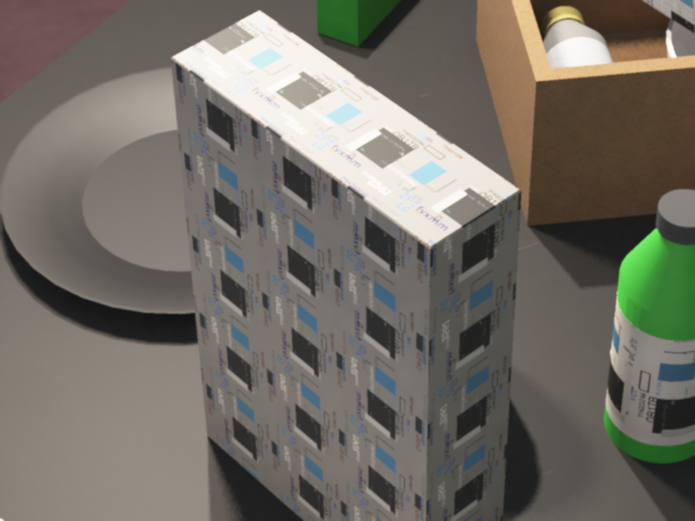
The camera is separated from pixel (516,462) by 117 centimeters.
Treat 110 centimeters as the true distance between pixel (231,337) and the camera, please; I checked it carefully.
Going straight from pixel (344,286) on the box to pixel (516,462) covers 24.7 centimeters.
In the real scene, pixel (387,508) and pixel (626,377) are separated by 17.3 centimeters, point to point.
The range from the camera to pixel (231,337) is 110 centimeters.
